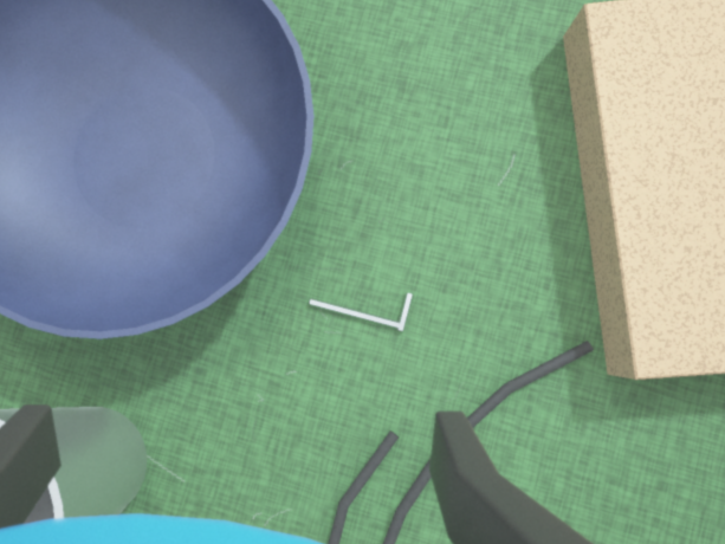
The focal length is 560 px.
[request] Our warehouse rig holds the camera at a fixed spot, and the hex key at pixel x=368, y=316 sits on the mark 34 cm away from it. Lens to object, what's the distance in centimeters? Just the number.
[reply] 34
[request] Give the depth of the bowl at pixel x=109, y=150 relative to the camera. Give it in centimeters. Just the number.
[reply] 35.3
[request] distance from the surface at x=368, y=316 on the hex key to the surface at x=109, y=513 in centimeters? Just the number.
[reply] 17.6
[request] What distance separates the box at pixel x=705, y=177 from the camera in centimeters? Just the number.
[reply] 31.3
